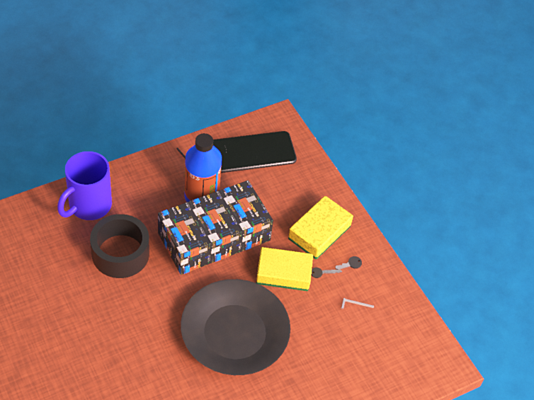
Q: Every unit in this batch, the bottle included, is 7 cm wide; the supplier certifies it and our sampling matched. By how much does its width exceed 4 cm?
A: 3 cm.
